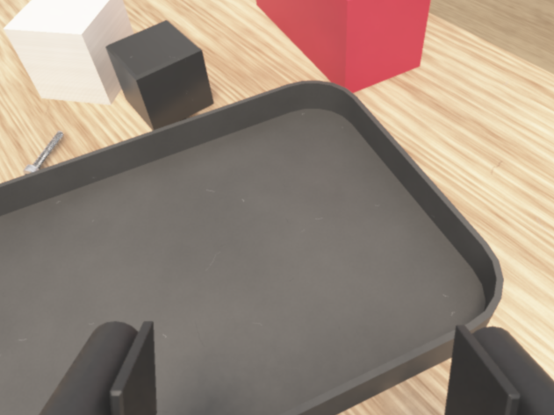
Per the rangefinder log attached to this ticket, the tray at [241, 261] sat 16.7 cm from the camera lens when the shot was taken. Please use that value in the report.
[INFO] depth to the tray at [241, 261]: 16.7 cm.
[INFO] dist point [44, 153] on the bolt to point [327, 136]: 11.3 cm.
